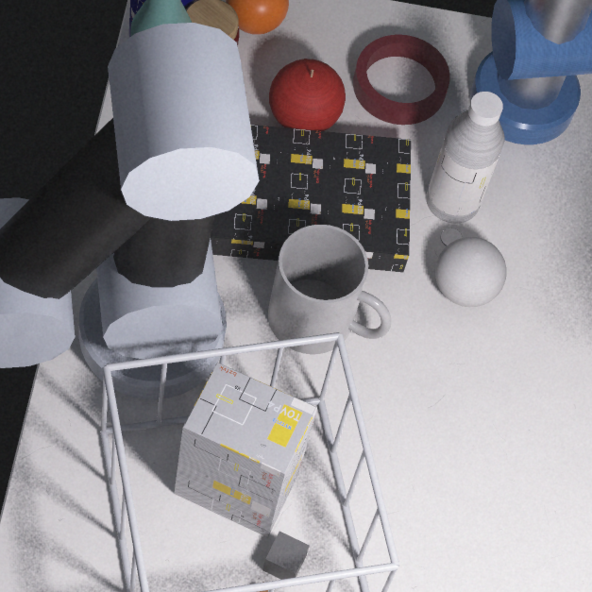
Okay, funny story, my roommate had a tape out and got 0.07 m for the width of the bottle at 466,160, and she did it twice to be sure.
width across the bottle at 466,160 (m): 0.07
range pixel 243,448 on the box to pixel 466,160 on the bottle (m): 0.51
